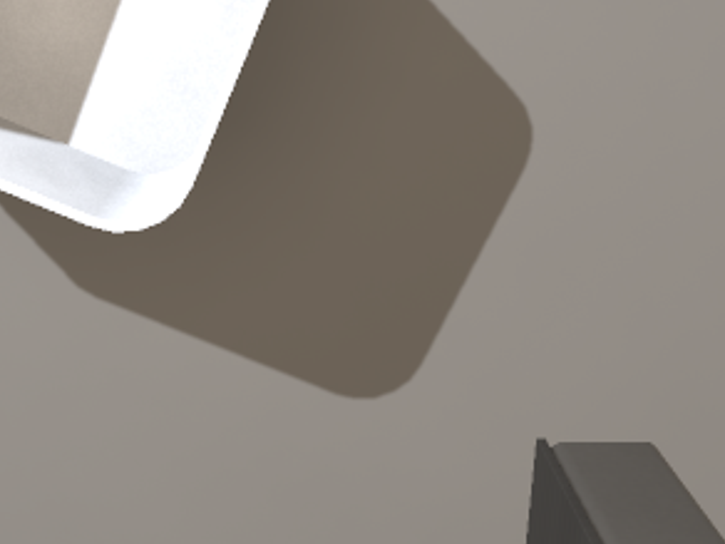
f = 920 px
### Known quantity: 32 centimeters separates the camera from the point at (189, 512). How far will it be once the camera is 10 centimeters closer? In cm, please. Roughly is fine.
22 centimeters

